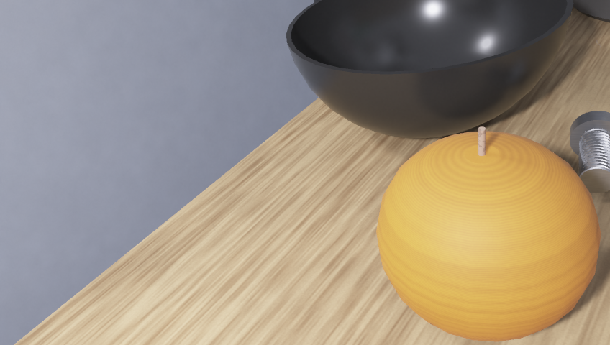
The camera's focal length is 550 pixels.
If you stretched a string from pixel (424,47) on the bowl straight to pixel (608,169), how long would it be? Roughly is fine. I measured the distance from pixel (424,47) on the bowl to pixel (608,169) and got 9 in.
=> 9 in
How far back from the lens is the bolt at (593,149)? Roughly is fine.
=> around 13 in
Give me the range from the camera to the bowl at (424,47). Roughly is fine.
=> around 20 in
